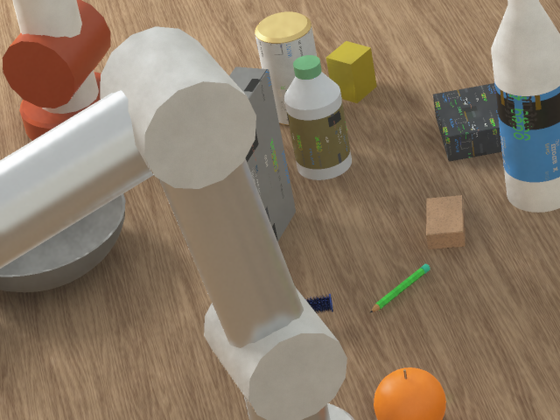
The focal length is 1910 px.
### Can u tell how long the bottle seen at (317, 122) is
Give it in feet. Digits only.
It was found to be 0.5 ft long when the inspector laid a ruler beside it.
0.5

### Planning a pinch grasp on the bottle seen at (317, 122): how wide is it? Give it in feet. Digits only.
0.2

